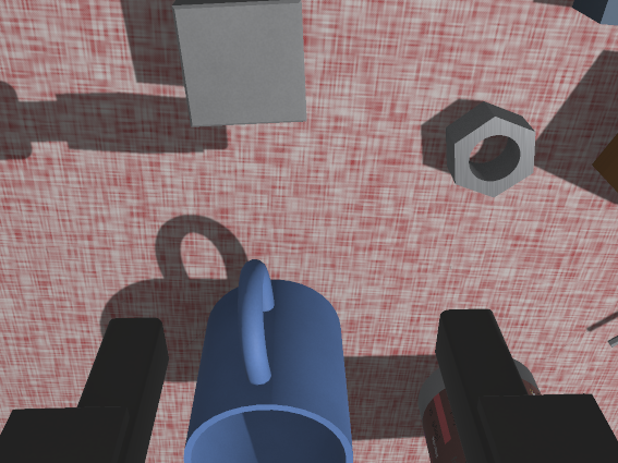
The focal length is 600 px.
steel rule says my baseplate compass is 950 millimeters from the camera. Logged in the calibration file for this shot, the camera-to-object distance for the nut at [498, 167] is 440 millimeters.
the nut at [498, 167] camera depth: 440 millimeters
